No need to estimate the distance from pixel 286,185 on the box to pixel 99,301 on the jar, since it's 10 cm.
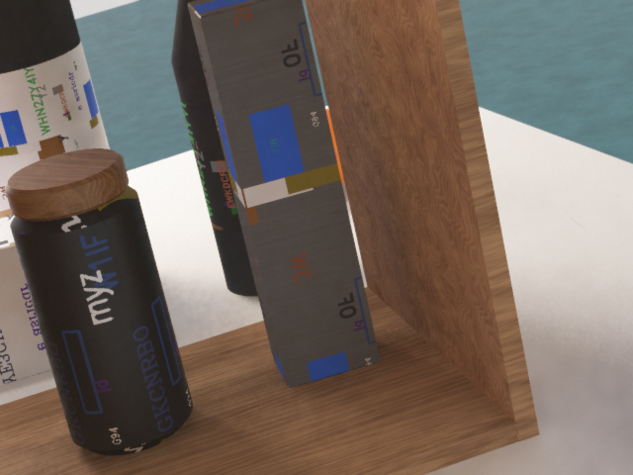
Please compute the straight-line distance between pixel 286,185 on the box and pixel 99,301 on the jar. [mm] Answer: 100 mm
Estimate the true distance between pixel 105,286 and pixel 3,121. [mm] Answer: 231 mm
